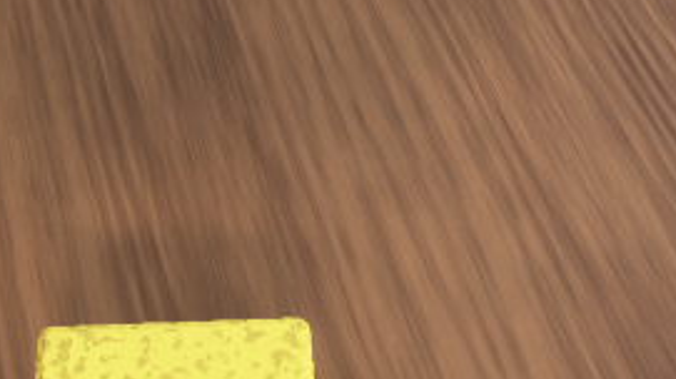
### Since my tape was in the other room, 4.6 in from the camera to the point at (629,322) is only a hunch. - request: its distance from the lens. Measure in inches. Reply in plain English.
I'd say 8 in.

